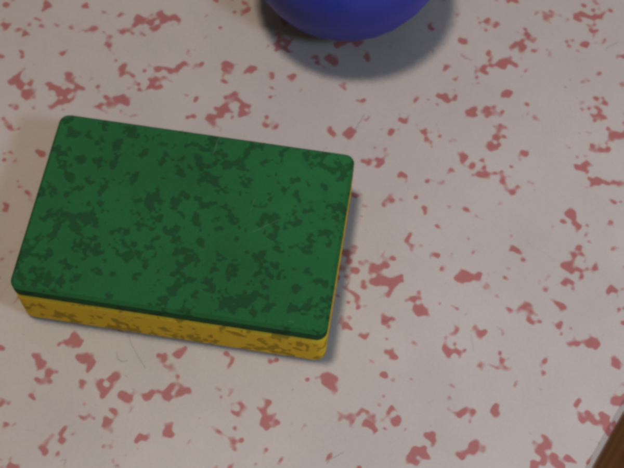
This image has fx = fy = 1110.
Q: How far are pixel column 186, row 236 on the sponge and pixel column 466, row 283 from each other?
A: 9.4 cm.
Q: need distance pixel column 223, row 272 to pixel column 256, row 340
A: 2.4 cm.
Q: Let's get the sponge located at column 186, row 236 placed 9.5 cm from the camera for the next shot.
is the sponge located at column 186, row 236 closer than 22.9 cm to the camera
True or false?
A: False.
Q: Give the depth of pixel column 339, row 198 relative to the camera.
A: 35.1 cm.
